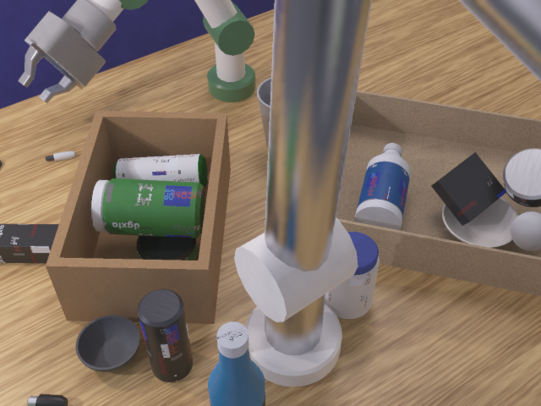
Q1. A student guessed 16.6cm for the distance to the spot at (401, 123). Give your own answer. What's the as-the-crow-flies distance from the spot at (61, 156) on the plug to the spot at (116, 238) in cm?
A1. 20.8cm.

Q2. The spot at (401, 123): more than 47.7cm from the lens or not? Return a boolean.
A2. True

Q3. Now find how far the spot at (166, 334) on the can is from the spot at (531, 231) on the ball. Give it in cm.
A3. 52.3cm.

